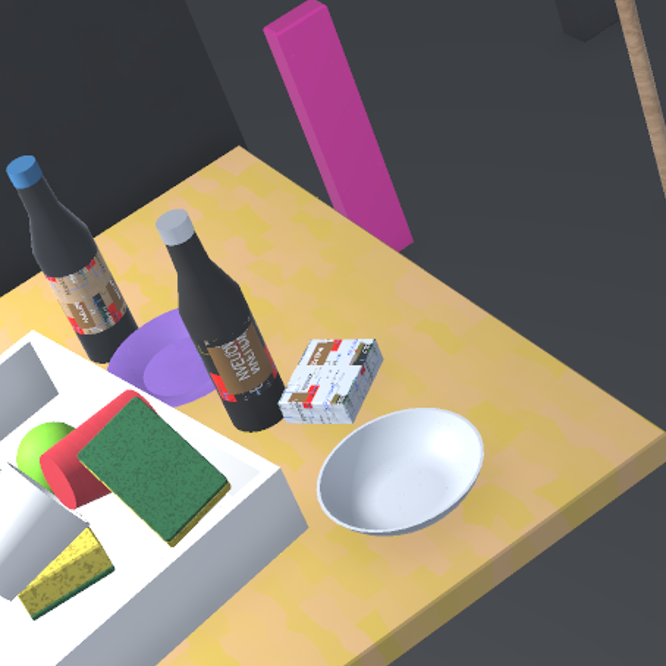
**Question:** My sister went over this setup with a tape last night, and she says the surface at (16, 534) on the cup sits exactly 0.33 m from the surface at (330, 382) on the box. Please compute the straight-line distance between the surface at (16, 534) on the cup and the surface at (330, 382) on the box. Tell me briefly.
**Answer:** It comes to 0.33 m.

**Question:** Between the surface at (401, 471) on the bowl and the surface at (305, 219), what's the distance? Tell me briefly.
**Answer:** Straight line: 0.44 m.

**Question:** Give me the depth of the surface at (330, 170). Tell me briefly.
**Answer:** 3.16 m.

